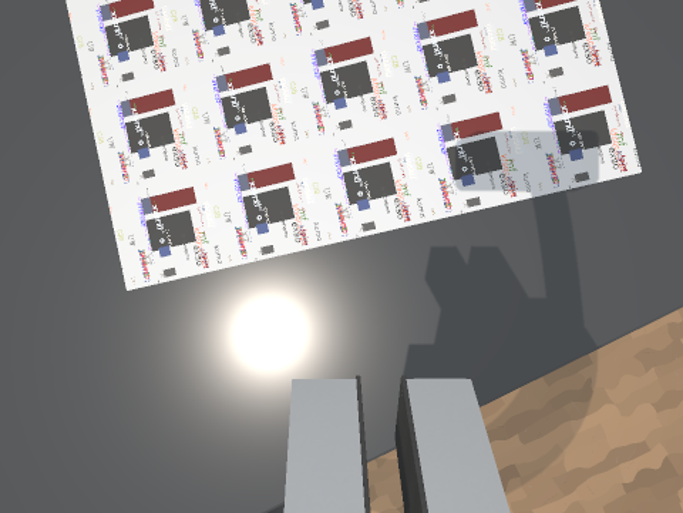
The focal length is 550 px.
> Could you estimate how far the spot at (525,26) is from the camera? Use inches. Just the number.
12.1
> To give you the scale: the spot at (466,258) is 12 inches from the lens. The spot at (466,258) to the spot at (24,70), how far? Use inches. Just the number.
11.1
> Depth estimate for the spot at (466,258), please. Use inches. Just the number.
12
